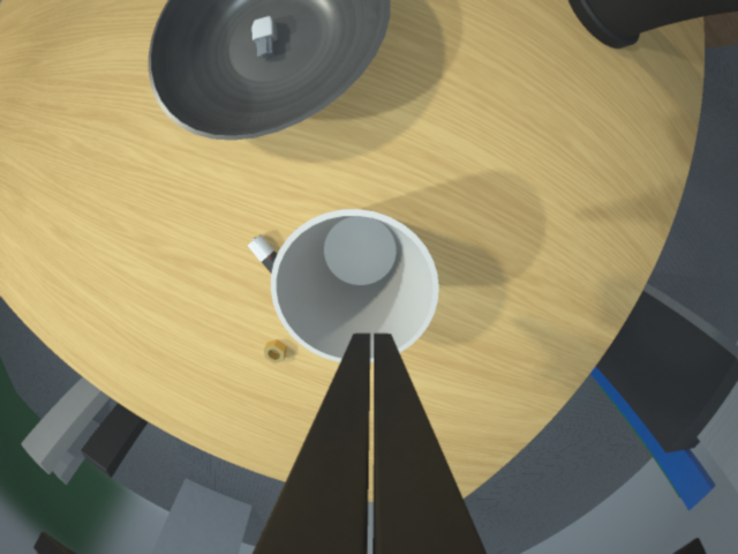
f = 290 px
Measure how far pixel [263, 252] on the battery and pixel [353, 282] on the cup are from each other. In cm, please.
7.6 centimeters
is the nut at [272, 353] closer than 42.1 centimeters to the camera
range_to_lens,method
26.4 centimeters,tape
Yep
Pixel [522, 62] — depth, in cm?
16.8 centimeters
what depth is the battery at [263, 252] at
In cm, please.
21.6 centimeters
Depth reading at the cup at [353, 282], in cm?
23.5 centimeters
